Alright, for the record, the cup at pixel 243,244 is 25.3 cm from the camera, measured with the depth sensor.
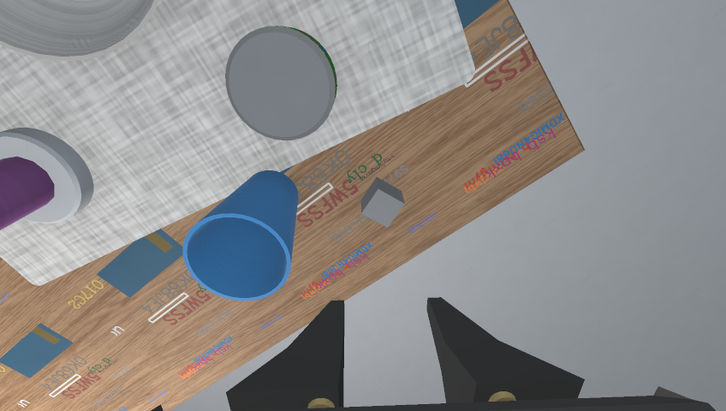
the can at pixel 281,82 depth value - 21.7 cm
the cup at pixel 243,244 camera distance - 25.3 cm
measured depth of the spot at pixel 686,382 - 139 cm
